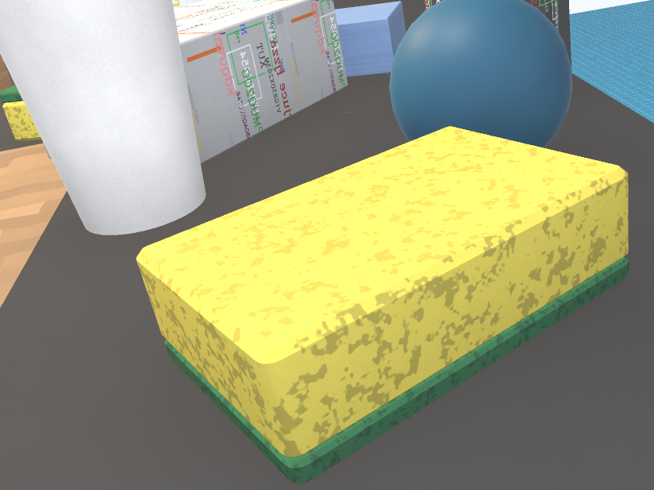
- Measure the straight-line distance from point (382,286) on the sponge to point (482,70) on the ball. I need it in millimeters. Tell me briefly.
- Looks like 113 mm.
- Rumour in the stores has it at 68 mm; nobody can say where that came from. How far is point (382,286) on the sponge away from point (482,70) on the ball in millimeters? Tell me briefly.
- Estimated: 113 mm.
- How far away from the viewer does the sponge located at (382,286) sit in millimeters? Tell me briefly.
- 149 mm, roughly.
